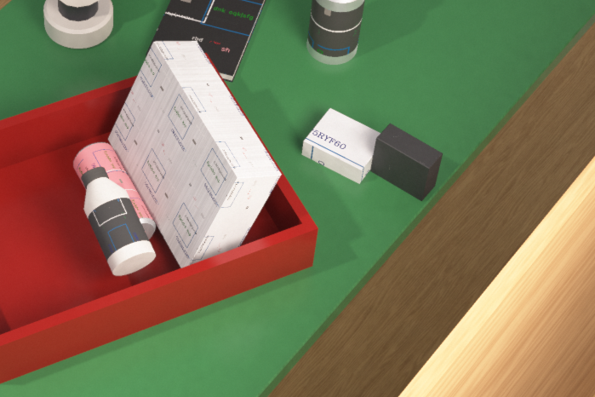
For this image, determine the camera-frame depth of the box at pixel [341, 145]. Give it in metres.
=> 2m
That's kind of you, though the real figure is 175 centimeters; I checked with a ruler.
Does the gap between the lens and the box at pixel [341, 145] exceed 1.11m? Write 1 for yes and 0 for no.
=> 1
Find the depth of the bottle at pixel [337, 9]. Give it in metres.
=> 1.78m
